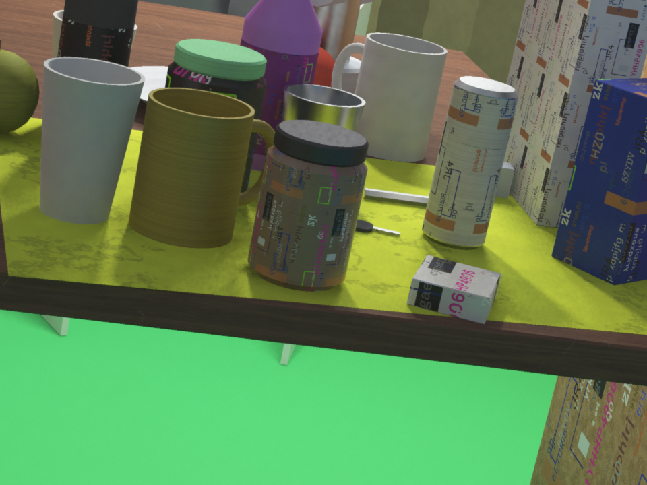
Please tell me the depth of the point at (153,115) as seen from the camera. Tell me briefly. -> The distance from the camera to the point at (153,115) is 113.5 centimeters.
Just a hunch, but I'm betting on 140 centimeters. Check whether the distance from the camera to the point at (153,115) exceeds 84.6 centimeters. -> yes
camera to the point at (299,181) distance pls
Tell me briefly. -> Seen from the camera, the point at (299,181) lies at a depth of 107.8 centimeters.
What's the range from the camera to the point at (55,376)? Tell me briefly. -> The camera sees the point at (55,376) at a depth of 285.9 centimeters.
